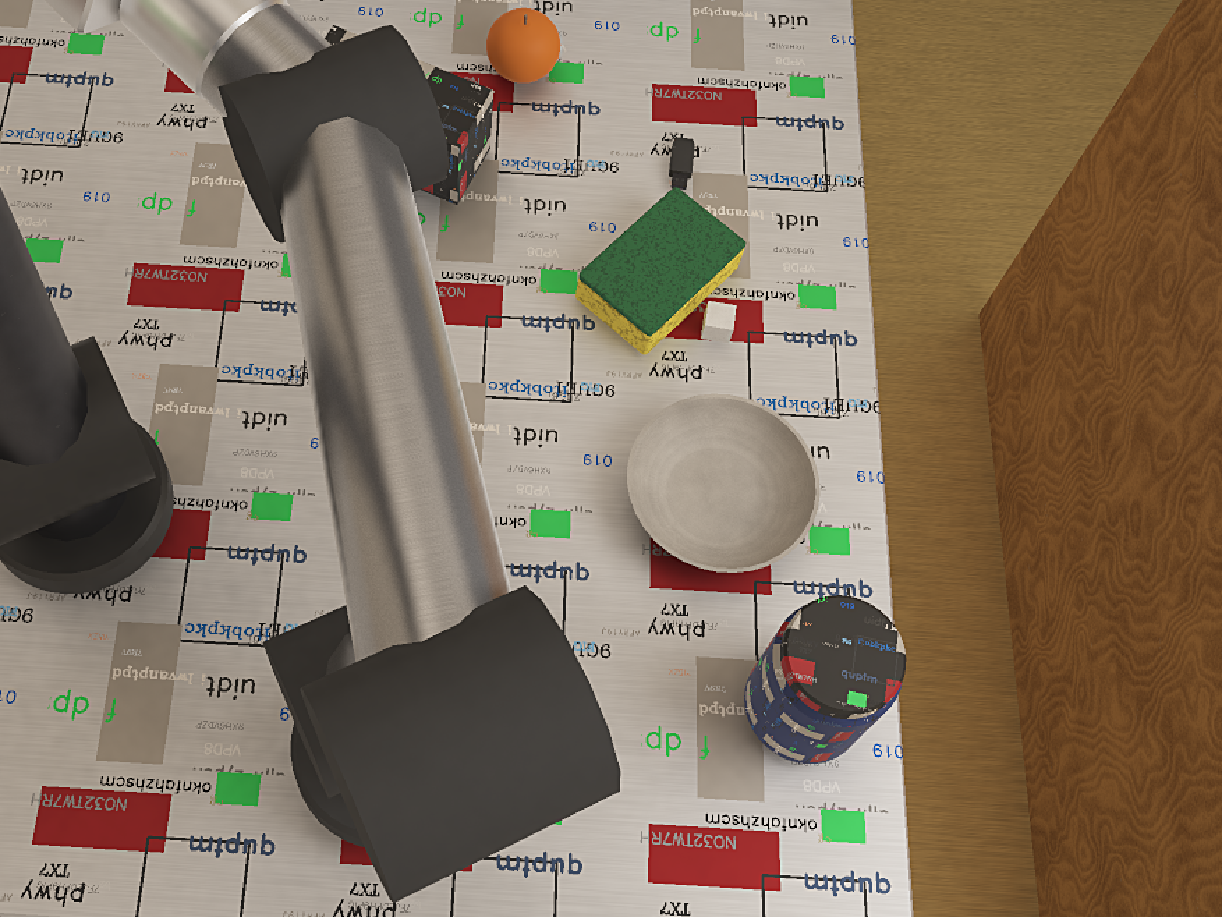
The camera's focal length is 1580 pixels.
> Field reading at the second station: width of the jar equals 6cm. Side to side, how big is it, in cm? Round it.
6cm, going by the figure you gave.
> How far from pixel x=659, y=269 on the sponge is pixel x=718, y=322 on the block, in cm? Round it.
4cm
